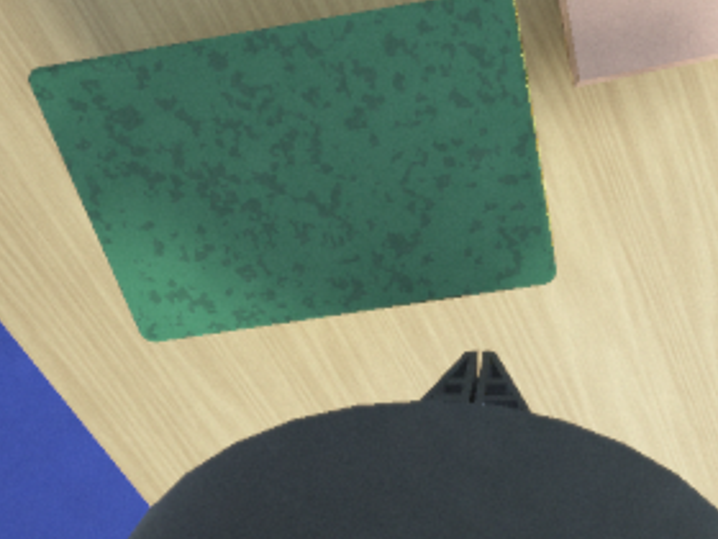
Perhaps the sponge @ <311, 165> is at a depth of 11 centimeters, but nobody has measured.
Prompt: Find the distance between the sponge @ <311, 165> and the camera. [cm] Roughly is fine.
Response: Roughly 12 centimeters.

